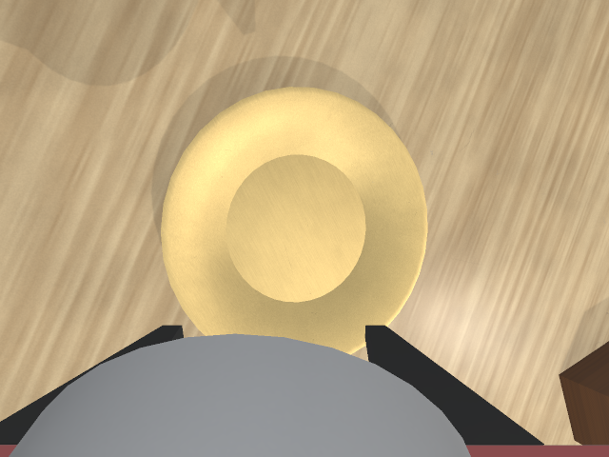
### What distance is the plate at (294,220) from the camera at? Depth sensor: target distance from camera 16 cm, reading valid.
16 cm.

